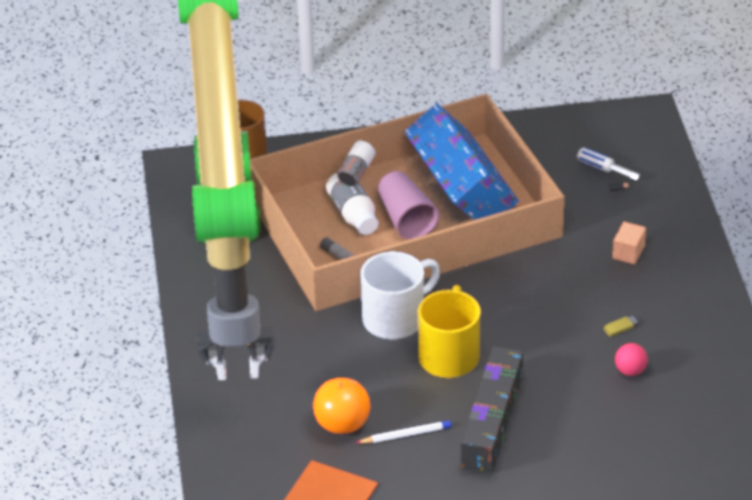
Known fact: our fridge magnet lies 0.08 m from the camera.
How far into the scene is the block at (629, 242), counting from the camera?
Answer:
3.43 m
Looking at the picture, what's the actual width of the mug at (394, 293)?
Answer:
0.08 m
